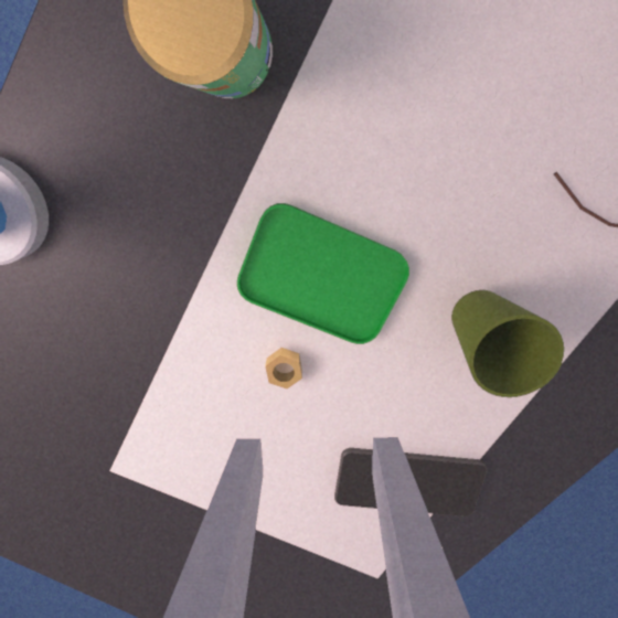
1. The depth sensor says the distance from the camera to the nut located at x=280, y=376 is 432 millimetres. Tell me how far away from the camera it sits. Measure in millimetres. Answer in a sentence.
The distance from the camera to the nut located at x=280, y=376 is 432 millimetres.
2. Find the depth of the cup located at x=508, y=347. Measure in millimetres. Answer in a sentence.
Measured from the camera, the cup located at x=508, y=347 is 392 millimetres away.
